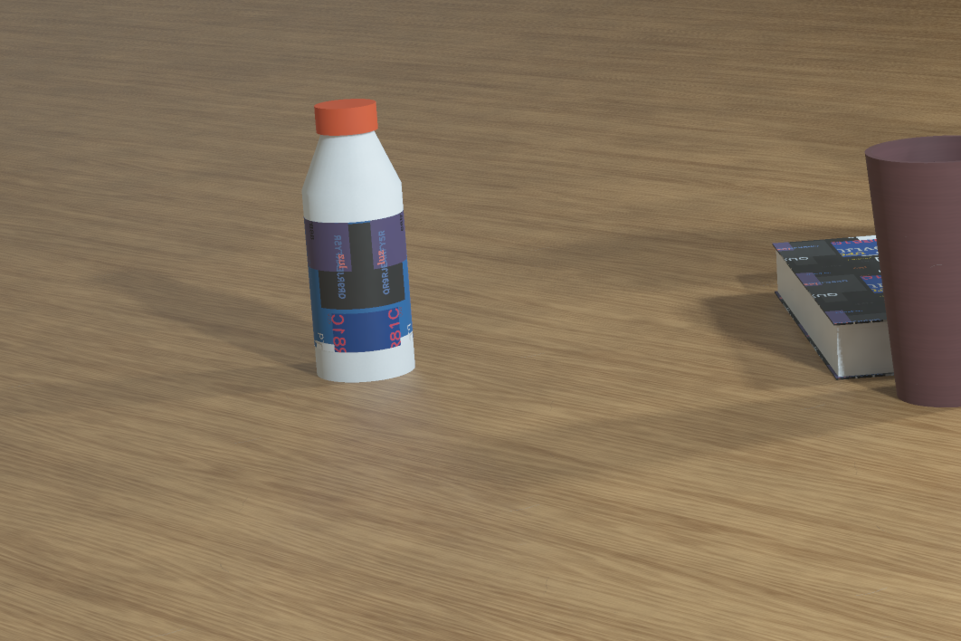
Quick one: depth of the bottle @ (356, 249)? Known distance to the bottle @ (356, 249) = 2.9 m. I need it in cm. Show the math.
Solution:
Distance from the camera = 290.0 cm (your figure)
Answer: 290.0 cm
